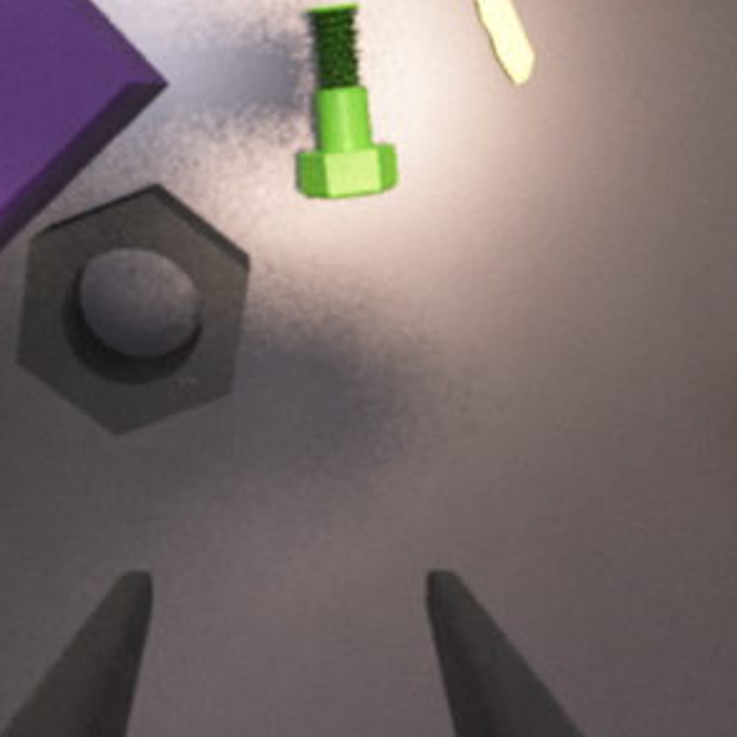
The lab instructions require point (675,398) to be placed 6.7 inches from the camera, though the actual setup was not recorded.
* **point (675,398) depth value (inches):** 8.5
